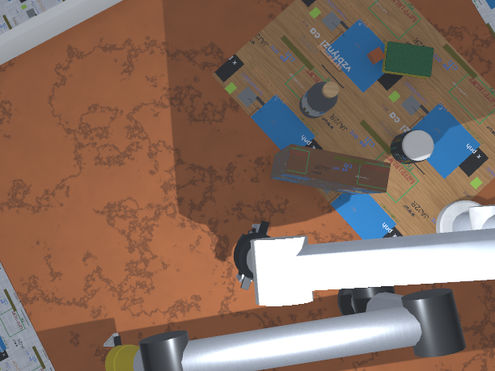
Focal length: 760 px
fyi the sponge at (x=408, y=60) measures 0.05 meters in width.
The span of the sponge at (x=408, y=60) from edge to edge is 0.05 meters.
